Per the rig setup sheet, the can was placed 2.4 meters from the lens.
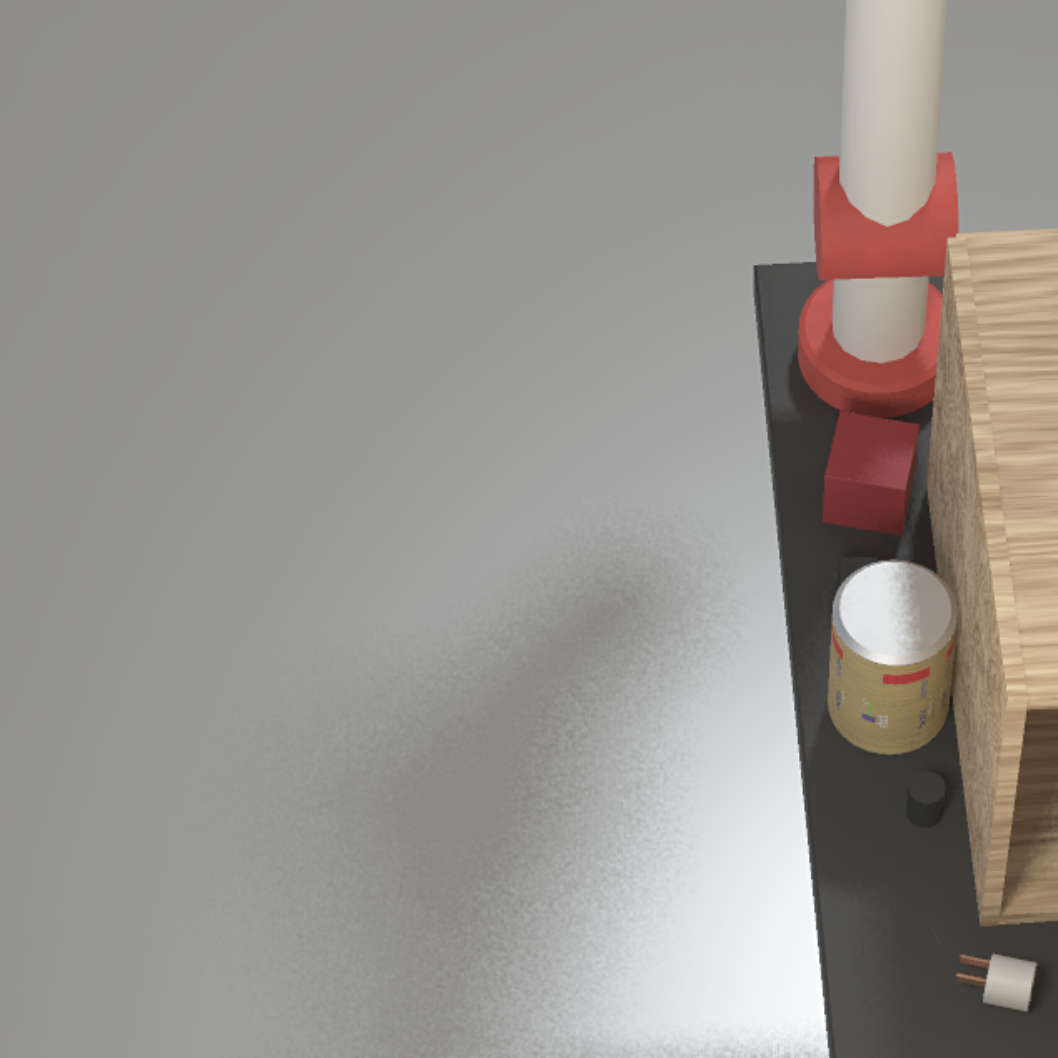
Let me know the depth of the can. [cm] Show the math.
Depth = 240.0 cm (as stated)
No estimate is needed, so the answer is 240.0 cm.
